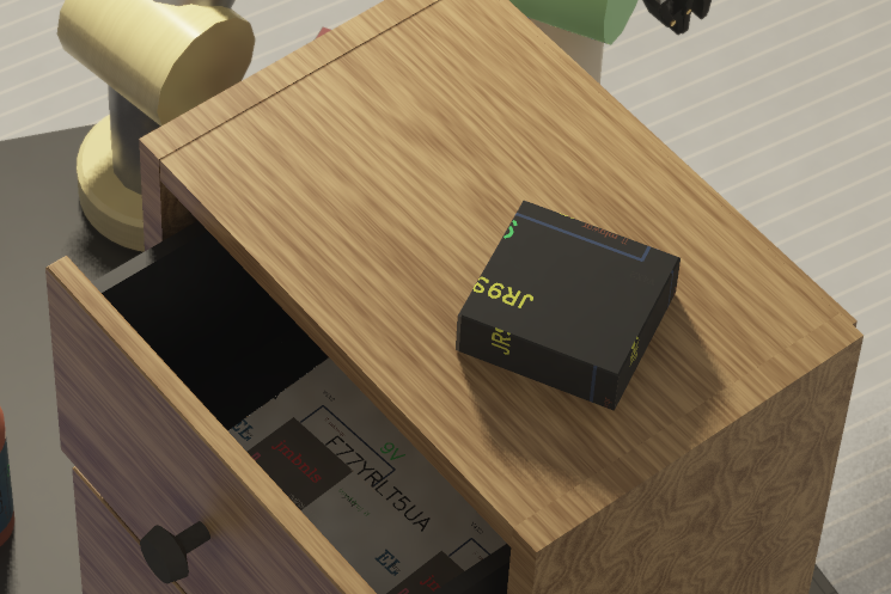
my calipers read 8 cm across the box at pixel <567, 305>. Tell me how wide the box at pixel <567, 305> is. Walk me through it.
True size: about 8.0 cm (as stated)
So the width is 8.0 cm.
